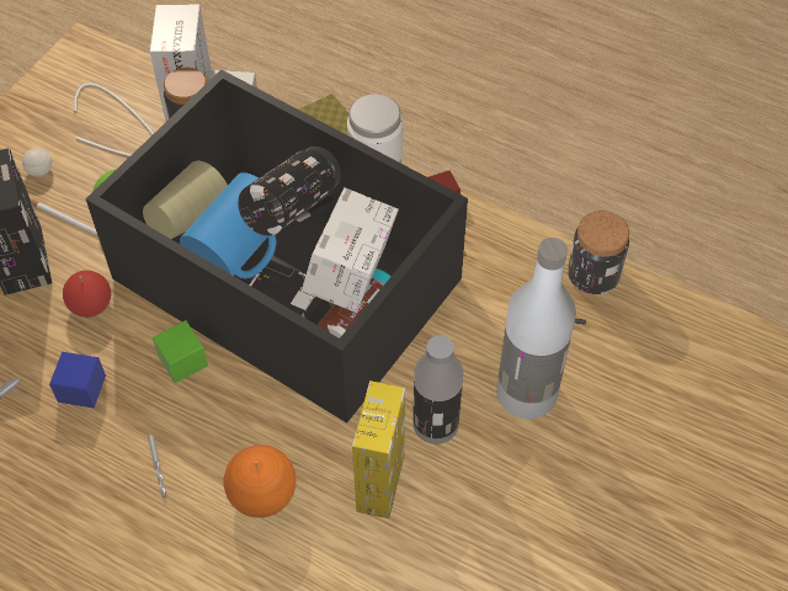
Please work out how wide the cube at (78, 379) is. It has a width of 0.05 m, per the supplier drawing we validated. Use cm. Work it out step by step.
True size ≈ 5.0 cm (as stated)
There's nothing to calculate: the width is 5.0 cm.
